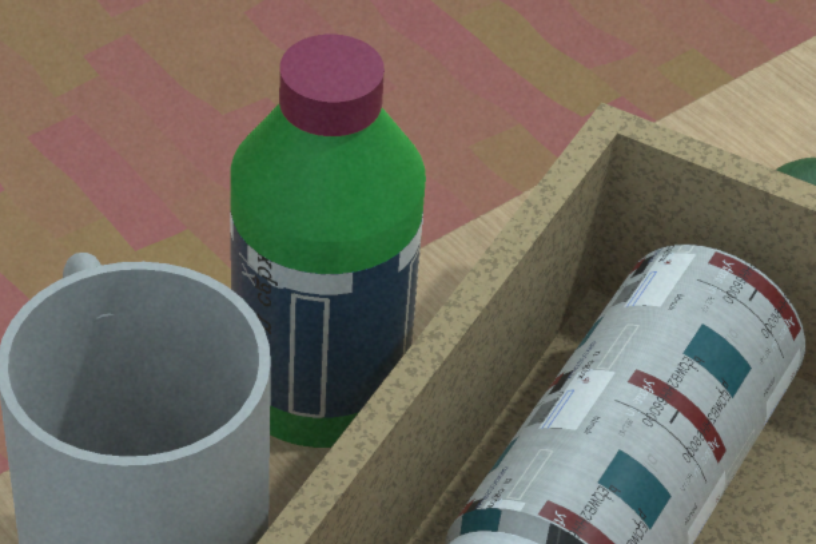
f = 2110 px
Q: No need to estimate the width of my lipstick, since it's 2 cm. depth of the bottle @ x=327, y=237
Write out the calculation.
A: True span ≈ 5.7 cm
Edges: (231, 237), (419, 244)
Span in the image = sqrt((419 - 231)^2 + (244 - 237)^2) = 188 px
Depth = focal length * true span / span in the image = 2110 * 5.7 / 188 = 64.0 cm
